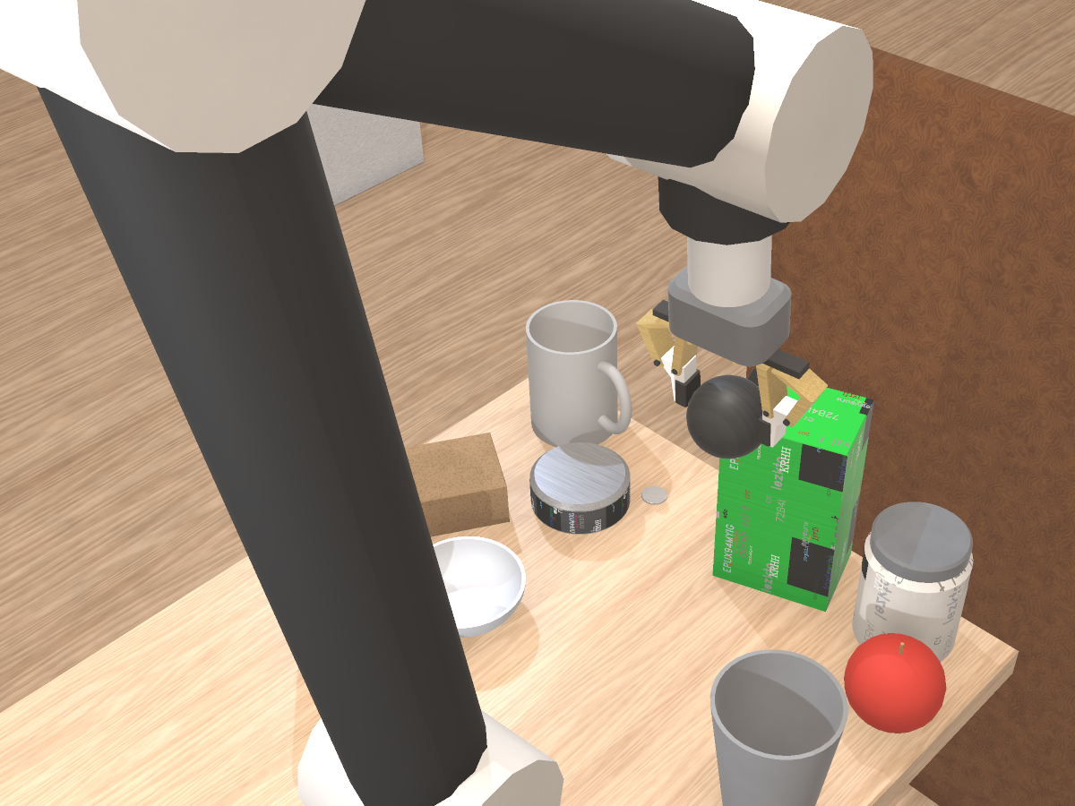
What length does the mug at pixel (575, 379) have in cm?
12.6
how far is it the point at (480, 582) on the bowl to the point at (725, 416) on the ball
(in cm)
29.8
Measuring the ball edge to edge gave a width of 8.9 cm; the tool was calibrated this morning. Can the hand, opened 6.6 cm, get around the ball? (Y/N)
N
